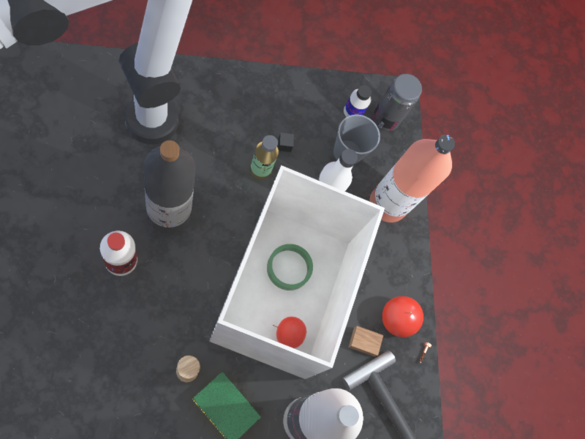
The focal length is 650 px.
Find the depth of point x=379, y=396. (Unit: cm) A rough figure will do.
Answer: 125 cm
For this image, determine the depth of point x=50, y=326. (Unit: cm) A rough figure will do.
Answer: 120 cm
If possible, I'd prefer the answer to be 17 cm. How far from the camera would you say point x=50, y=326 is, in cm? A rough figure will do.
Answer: 120 cm
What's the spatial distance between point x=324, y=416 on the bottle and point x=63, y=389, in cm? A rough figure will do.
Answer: 50 cm
